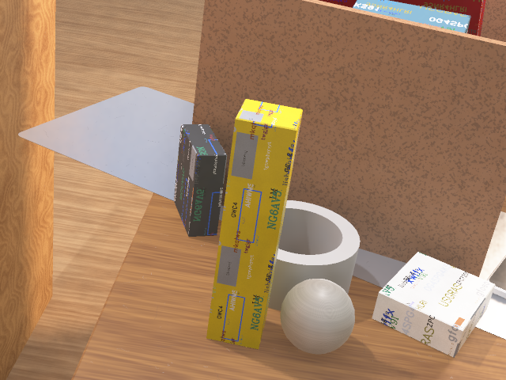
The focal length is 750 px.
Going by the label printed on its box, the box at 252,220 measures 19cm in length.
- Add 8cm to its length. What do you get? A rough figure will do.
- 27cm
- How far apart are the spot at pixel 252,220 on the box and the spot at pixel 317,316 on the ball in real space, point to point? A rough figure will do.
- 9cm
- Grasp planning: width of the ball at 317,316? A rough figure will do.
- 6cm
